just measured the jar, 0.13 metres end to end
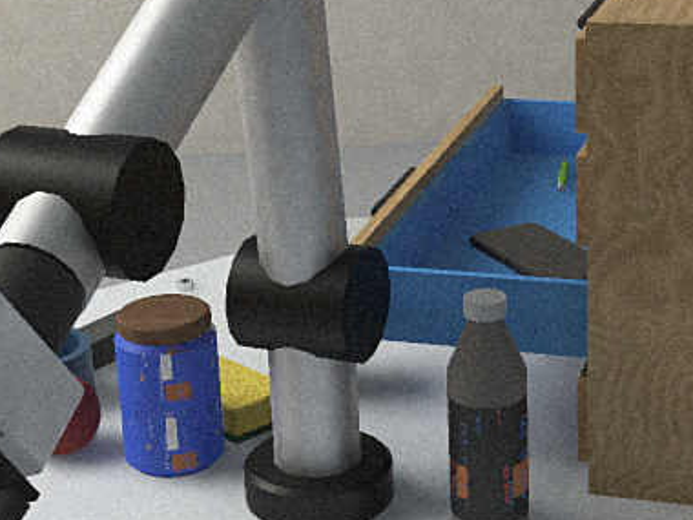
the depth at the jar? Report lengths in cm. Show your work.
Physical size ≈ 13.0 cm (given)
Edges: (162, 294), (175, 476)
Apparent size = √((175 − 162)² + (476 − 294)²) = 182 px
Focal length ≈ 1770 px
Depth = focal length × physical size ÷ apparent size = 1770 × 13.0 ÷ 182 = 126.4 cm
